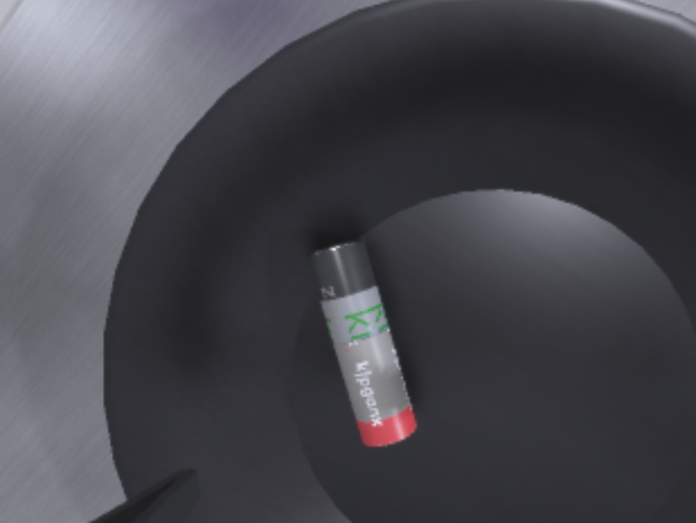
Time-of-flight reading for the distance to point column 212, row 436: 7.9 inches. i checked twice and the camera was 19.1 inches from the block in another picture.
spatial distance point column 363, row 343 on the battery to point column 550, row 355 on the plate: 2.5 inches
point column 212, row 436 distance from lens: 7.9 inches
